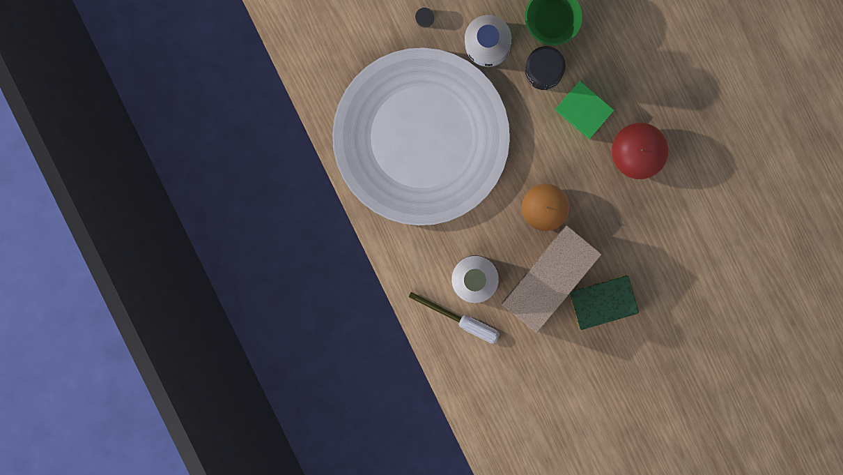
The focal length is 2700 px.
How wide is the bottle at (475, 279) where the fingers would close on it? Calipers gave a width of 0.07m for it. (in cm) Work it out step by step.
Actual size ≈ 7.0 cm (your figure)
So the width is 7.0 cm.
